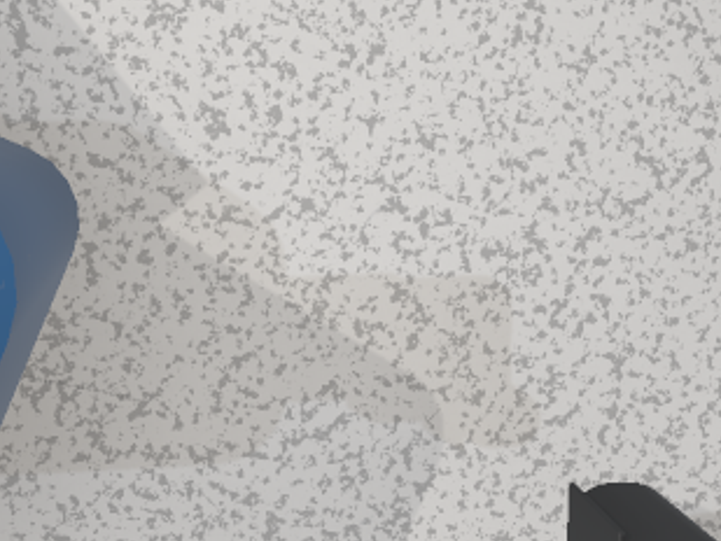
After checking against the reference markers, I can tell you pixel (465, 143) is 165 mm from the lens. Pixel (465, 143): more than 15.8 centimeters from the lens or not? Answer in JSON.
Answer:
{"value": true}
